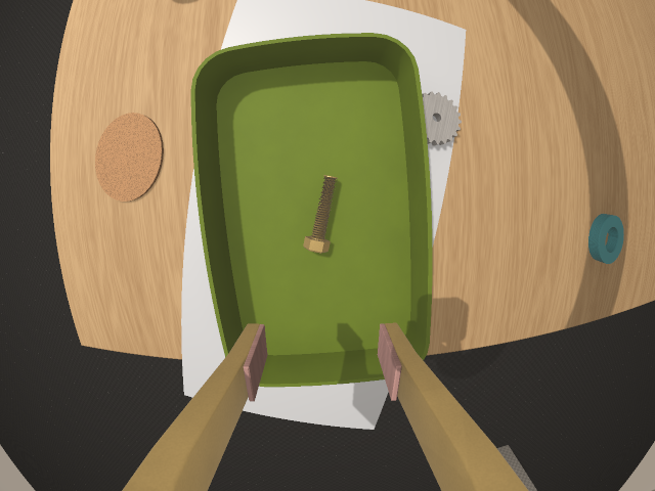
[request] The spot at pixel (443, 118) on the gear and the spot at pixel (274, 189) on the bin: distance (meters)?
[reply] 0.161 m
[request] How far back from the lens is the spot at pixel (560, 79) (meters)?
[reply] 0.229 m
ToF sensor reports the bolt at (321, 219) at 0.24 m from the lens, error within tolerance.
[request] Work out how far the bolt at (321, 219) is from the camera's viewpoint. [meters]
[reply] 0.24 m
